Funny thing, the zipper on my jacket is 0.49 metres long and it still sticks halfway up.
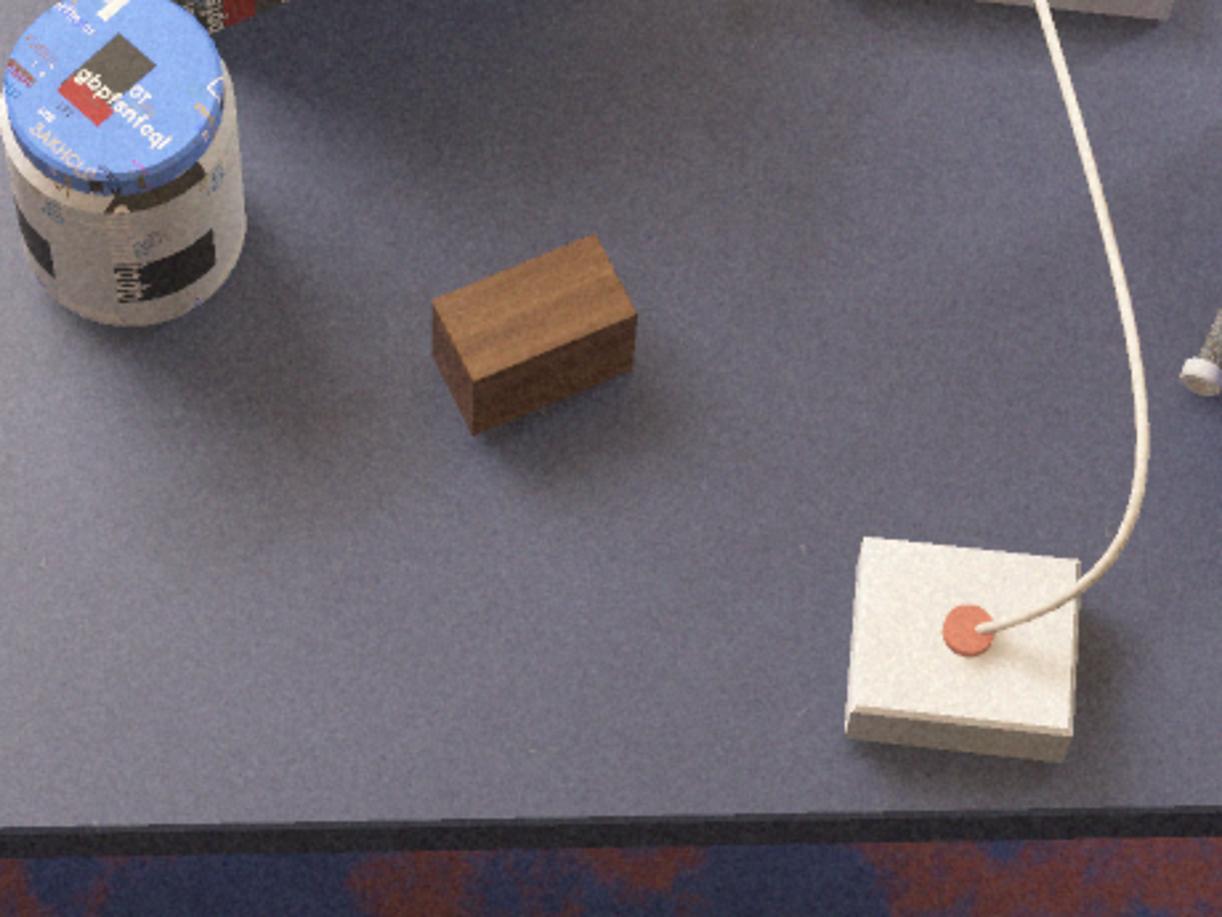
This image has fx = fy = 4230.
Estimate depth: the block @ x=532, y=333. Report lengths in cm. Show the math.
Real size ≈ 7.1 cm
Edges: (442, 372), (626, 295)
Size in the image = sqrt((626 - 442)^2 + (372 - 295)^2) = 199 px
Depth = focal length * real size / size in the image = 4230 * 7.1 / 199 = 150.9 cm
